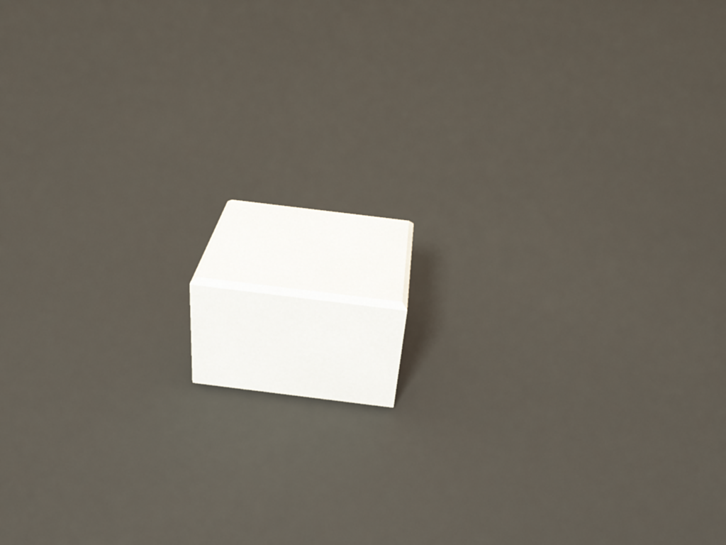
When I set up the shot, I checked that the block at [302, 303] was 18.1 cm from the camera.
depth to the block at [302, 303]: 18.1 cm
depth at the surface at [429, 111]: 34.3 cm
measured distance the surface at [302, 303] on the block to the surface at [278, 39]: 24.8 cm
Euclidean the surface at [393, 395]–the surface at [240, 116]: 16.5 cm
